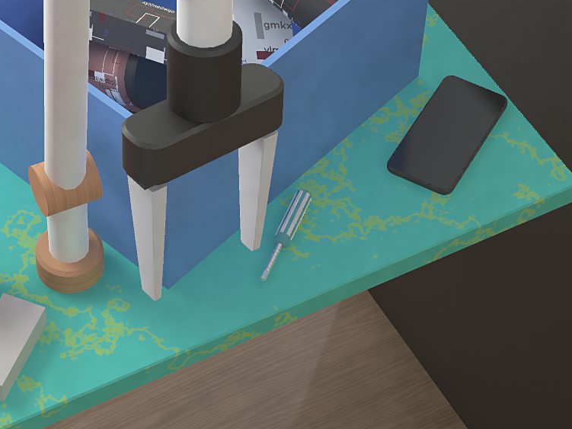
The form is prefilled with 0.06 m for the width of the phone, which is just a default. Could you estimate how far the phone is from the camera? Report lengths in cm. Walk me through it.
Actual size: about 7.5 cm
Endpoints: (418, 115), (476, 153)
Apparent size = sqrt((476 - 418)^2 + (153 - 115)^2) = 69 px
Focal length: about 2110 px
Depth = focal length * actual size / apparent size = 2110 * 7.5 / 69 = 229.3 cm
